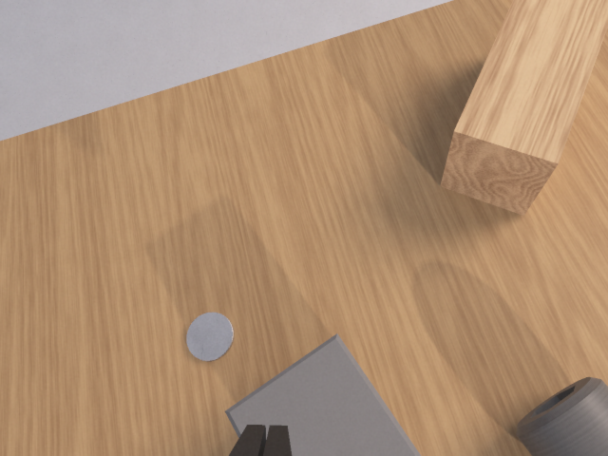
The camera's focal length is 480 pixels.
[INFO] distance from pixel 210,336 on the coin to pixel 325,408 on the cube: 6.8 cm
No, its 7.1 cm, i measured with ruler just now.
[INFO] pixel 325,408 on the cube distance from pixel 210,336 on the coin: 7.1 cm
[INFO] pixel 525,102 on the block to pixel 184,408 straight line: 17.3 cm
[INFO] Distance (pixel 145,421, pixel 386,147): 15.5 cm
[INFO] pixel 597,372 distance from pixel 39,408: 21.7 cm
